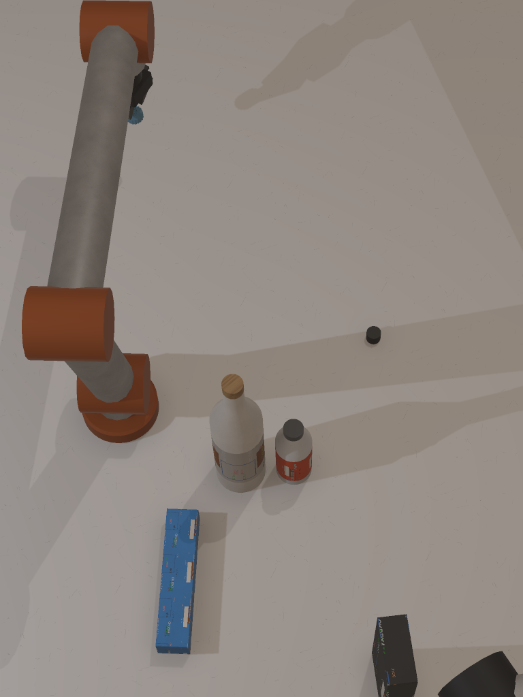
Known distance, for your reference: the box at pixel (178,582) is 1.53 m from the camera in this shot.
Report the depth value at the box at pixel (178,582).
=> 1.53 m
